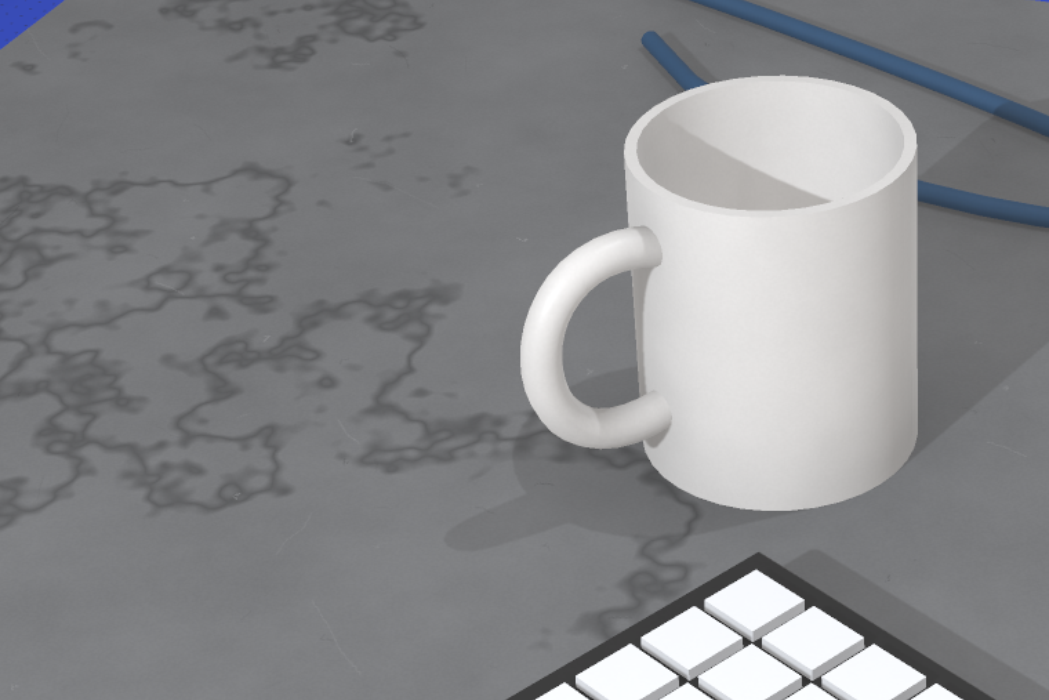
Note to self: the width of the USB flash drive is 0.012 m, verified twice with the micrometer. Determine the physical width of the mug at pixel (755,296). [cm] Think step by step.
Depth ≈ 68.0 cm
Edge pixels: (537, 293), (917, 293)
Size in the image = 917 − 537 = 380 px
Focal length ≈ 2860 px
Actual size = depth × size in the image / focal length = 68.0 × 380 / 2860 = 9.0 cm
